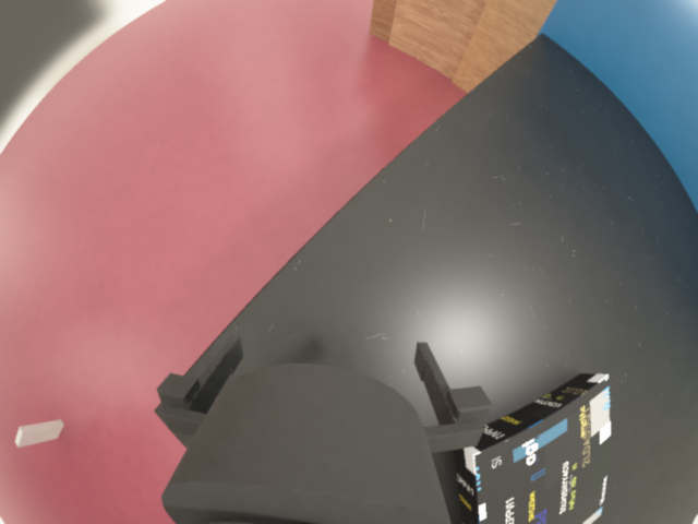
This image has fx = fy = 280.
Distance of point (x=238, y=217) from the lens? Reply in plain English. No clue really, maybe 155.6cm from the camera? Depth: 112.8cm.
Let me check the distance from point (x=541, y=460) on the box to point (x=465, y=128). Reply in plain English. ~38.5cm
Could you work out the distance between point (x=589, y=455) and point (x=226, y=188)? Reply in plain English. I'd say 139.8cm.
